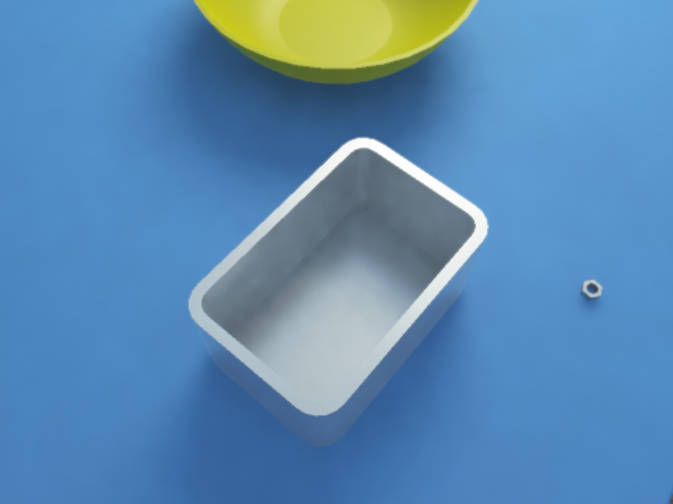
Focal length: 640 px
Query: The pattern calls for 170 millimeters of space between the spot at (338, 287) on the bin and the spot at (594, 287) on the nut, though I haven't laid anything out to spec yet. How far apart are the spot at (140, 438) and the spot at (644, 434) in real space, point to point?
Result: ~246 millimeters
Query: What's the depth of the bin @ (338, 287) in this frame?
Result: ~345 millimeters
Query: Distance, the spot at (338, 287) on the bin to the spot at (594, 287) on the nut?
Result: ~139 millimeters
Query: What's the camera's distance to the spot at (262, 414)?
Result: ~315 millimeters
